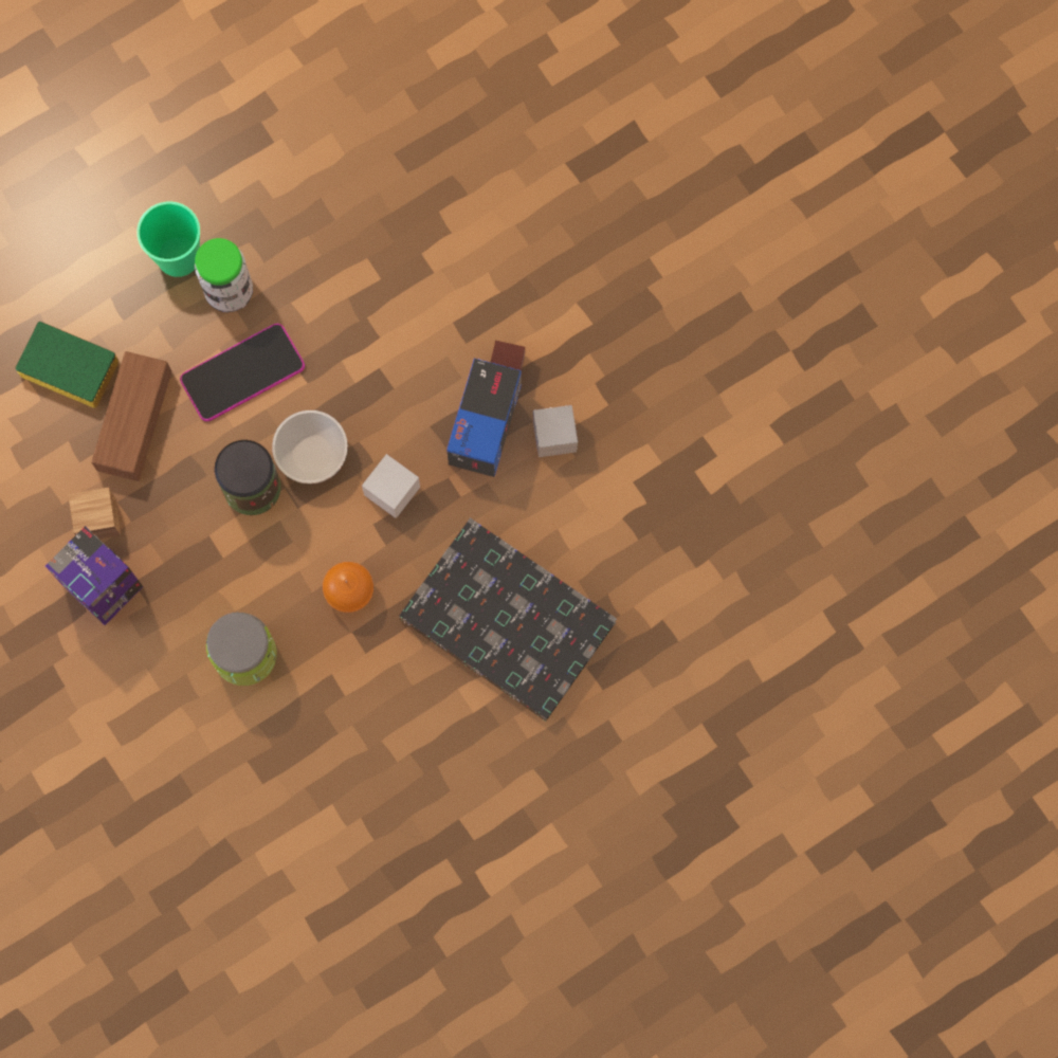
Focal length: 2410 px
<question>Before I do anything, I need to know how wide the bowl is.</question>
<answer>roughly 10 centimeters</answer>
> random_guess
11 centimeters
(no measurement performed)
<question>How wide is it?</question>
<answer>roughly 10 centimeters</answer>
